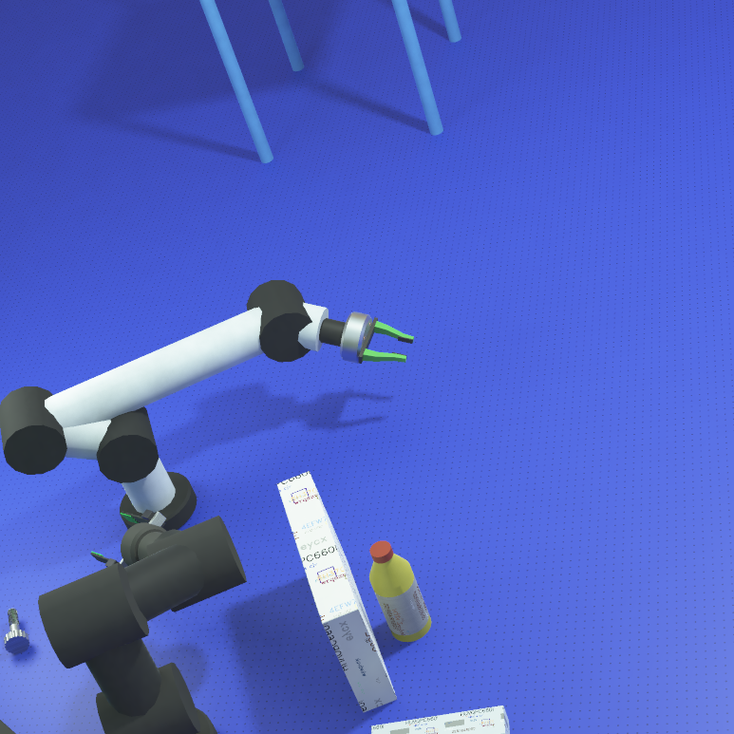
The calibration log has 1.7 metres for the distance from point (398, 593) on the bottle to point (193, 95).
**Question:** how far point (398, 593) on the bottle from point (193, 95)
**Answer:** 1.7 metres.

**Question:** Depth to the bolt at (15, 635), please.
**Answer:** 2.08 metres.

